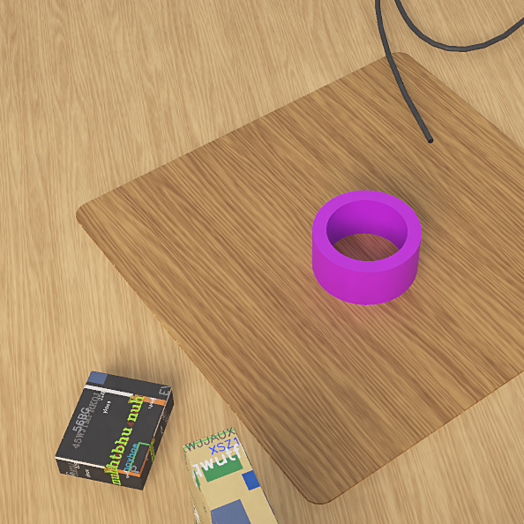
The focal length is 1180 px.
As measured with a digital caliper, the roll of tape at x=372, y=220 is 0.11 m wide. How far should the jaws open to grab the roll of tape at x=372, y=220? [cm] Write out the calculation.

Real span = 11.0 cm (as stated)
Answer: 11.0 cm
